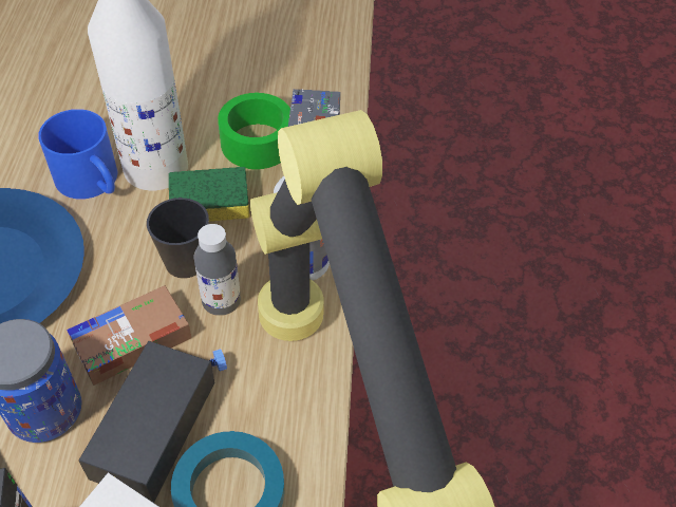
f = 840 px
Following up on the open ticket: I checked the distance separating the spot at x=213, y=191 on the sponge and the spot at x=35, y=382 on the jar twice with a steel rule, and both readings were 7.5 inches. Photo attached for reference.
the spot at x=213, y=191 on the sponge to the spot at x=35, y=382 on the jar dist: 7.5 inches
